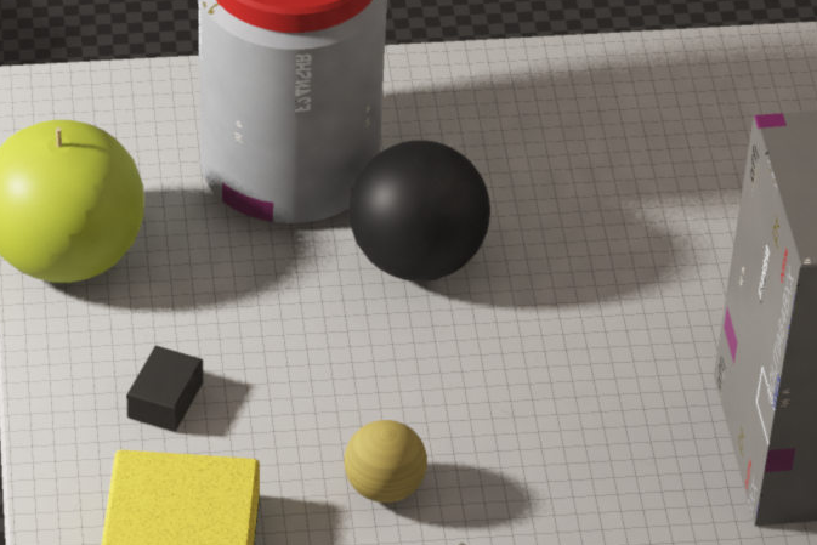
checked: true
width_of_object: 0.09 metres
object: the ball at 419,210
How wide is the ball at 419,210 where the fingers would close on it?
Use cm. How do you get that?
Physical size = 9.0 cm (given)
Answer: 9.0 cm
